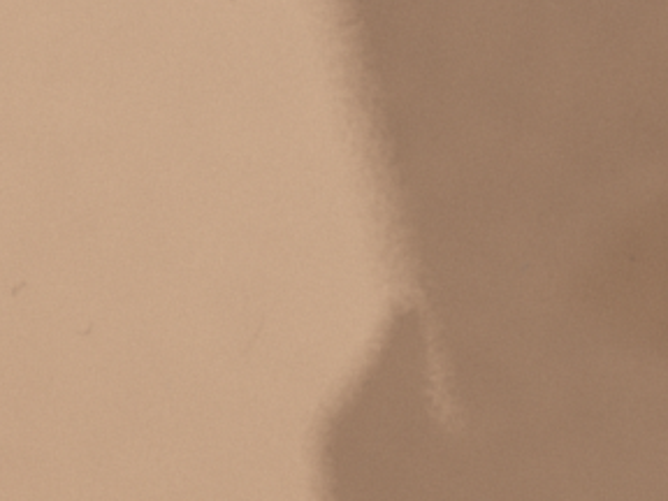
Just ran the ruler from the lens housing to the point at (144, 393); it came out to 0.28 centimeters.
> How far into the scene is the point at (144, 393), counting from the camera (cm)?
About 38.5 centimeters, going by the photo. Is 0.28 centimeters a typo?
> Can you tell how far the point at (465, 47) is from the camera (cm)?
approximately 32.7 centimeters
